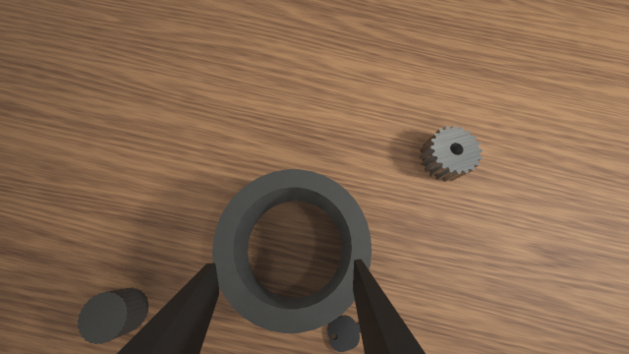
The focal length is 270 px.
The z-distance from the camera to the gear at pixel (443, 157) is 22.3 centimeters.
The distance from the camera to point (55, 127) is 24.2 centimeters.
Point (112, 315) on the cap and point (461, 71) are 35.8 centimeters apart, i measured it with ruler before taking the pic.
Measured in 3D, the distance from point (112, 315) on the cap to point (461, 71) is 35.8 centimeters.
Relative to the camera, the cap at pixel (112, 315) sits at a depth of 17.9 centimeters.
